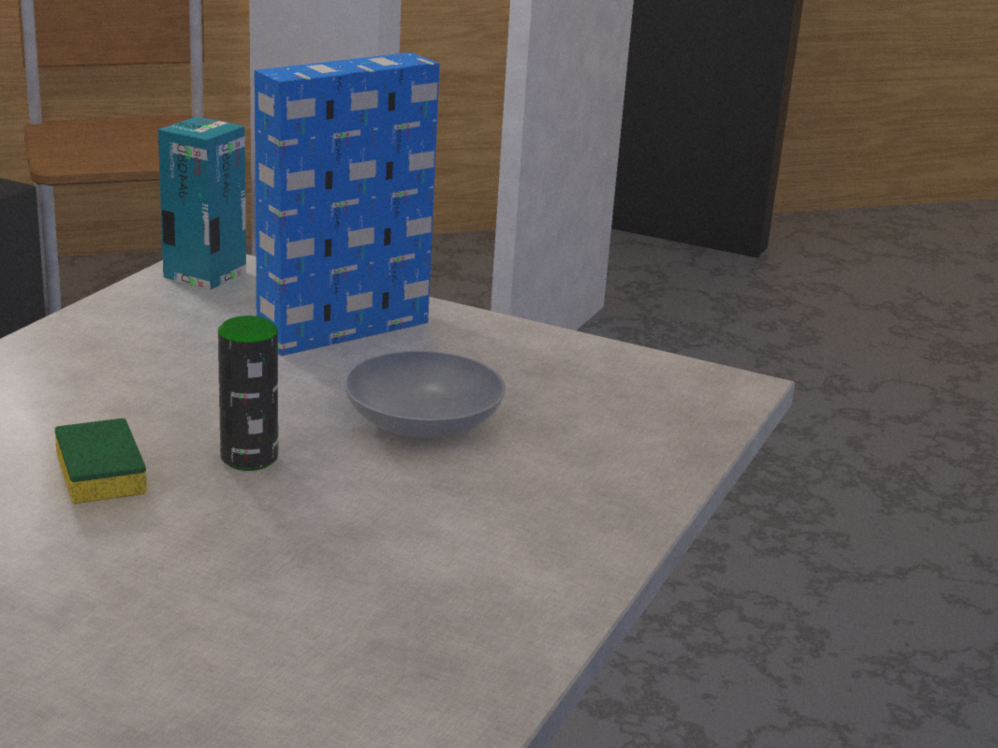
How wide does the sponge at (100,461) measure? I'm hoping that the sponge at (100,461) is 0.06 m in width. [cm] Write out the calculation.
Depth ≈ 129.9 cm
Edge pixels: (61, 465), (140, 454)
Size in pixels = √((140 - 61)² + (465 - 454)²) = 80 px
Focal length ≈ 1490 px
True size = depth · size in pixels / focal length = 129.9 · 80 / 1490 = 7.0 cm
